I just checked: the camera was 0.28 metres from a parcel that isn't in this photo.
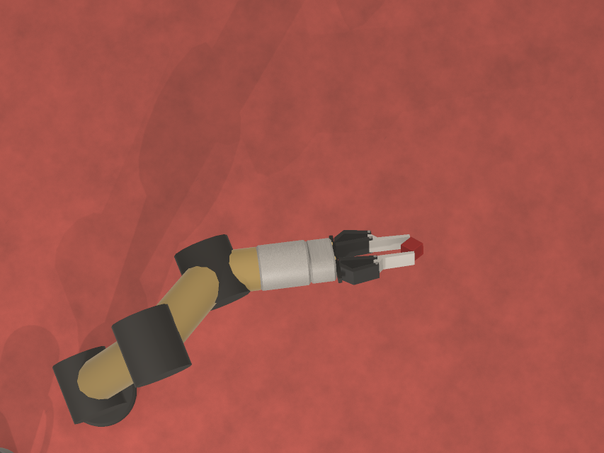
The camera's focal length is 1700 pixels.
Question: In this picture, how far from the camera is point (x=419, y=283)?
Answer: around 2.81 metres

